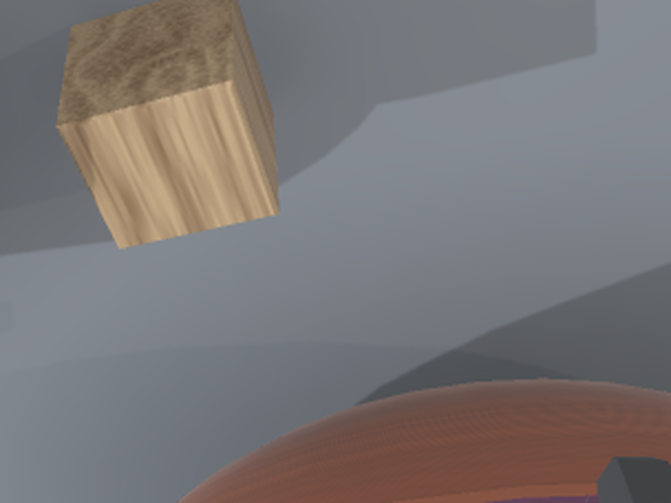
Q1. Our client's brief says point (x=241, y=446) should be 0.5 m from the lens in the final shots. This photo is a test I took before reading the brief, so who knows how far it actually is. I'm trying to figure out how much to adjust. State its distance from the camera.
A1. Measured from the camera, point (x=241, y=446) is 0.225 m away.

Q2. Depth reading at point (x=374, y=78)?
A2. The distance from the camera to point (x=374, y=78) is 0.159 m.

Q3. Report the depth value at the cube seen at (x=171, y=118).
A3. The z-distance from the camera to the cube seen at (x=171, y=118) is 0.13 m.

